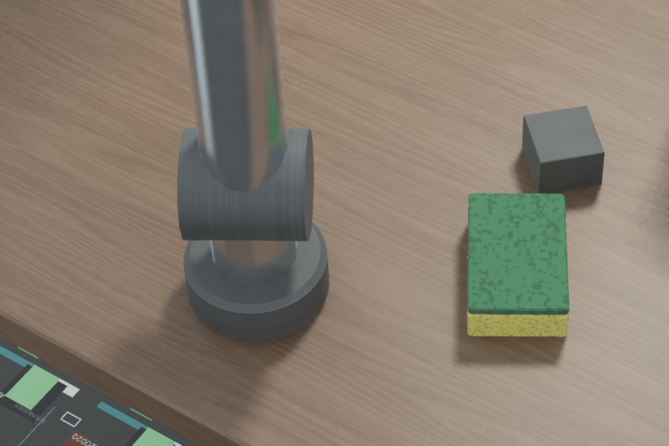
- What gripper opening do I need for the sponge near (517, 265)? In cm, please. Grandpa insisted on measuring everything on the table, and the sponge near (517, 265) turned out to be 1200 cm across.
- About 6 cm, going by the photo. Is 1200 cm a typo?
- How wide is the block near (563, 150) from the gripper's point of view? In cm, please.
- 5.1 cm
